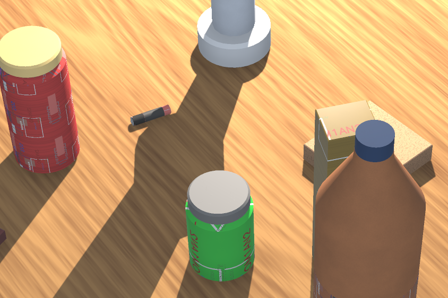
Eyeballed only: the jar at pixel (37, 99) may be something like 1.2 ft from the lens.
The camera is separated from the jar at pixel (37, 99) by 4.6 ft.
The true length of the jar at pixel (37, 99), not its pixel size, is 0.5 ft.
